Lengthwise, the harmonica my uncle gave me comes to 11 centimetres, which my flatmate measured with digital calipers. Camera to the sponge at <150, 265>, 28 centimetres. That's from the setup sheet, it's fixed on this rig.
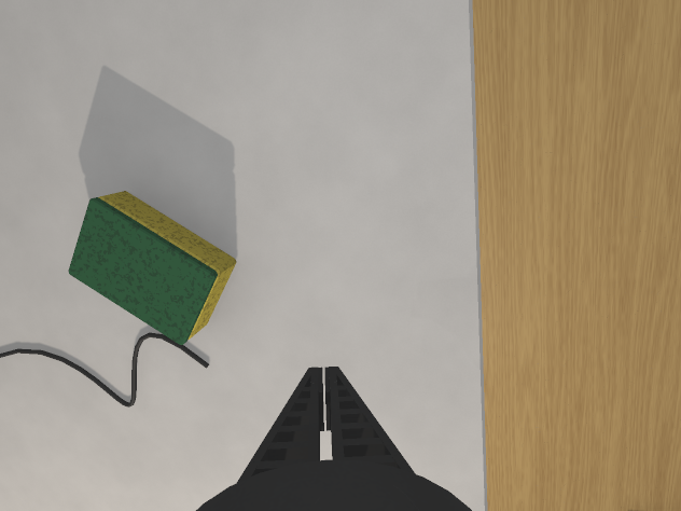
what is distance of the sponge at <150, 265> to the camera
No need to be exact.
28 centimetres from the camera.
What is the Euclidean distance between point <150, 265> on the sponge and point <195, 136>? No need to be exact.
I get 9 centimetres.
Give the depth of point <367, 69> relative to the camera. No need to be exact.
It's 25 centimetres away.
